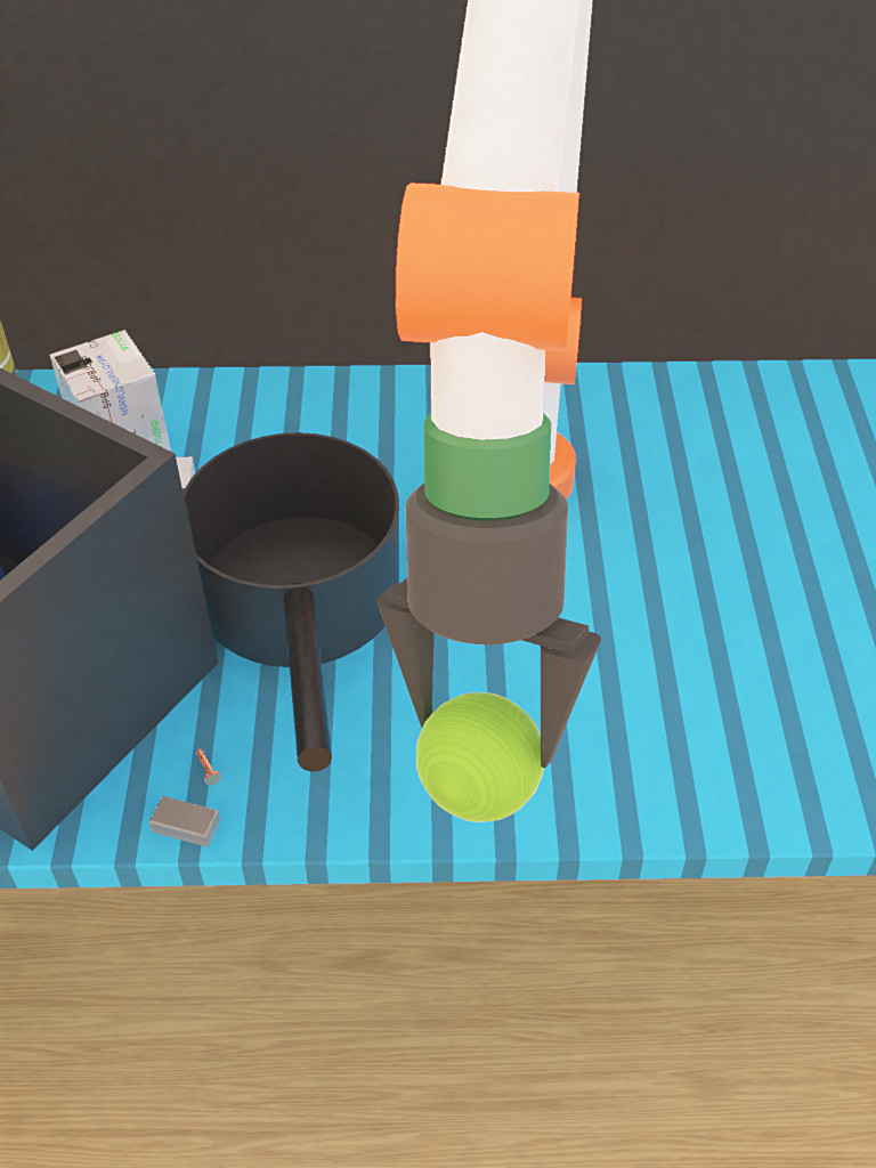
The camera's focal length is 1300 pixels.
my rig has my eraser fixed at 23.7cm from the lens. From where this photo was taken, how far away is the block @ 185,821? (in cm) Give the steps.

True size ≈ 4.5 cm
Edge pixels: (154, 813), (216, 829)
Size in the image = √((216 - 154)² + (829 - 813)²) = 64 px
Depth = focal length × true size / size in the image = 1300 × 4.5 / 64 = 91.4 cm
